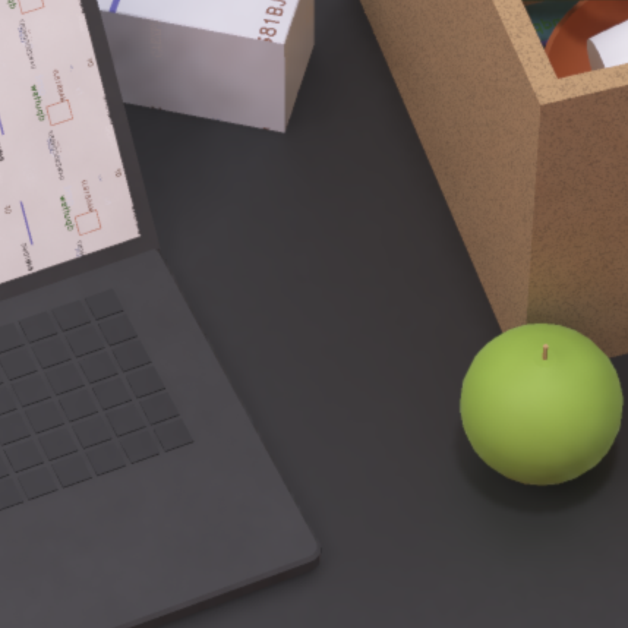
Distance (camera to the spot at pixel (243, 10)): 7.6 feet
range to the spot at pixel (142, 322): 7.4 feet
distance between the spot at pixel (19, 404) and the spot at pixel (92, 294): 0.3 feet
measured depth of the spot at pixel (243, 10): 7.6 feet
